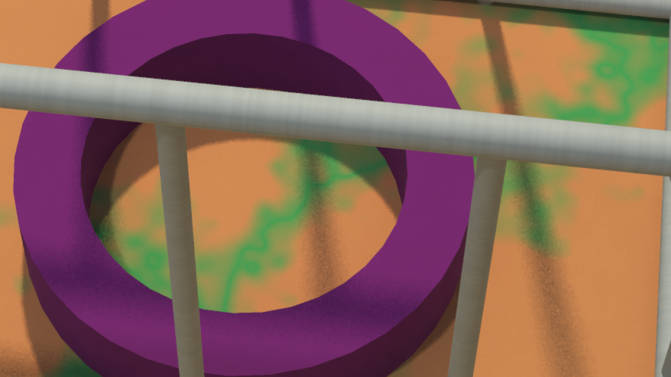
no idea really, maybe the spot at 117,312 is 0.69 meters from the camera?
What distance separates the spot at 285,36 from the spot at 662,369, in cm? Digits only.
11.9
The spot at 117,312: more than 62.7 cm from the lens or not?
no
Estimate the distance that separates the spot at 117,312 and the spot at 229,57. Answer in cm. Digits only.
8
